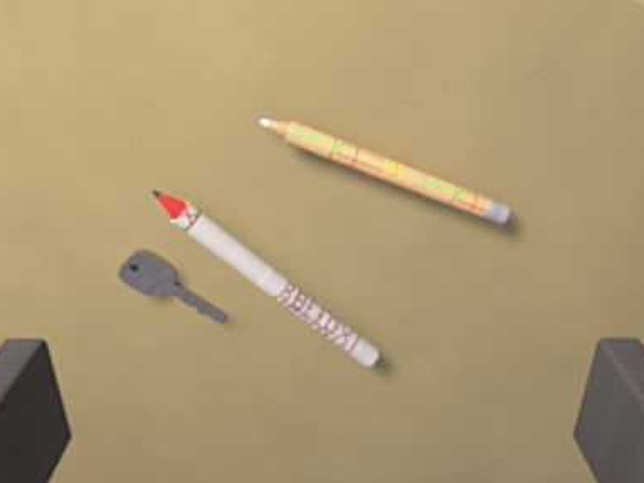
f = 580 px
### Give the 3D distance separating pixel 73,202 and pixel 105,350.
9 cm.

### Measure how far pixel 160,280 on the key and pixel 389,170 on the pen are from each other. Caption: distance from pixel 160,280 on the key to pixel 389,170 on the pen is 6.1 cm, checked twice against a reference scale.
6.1 cm.

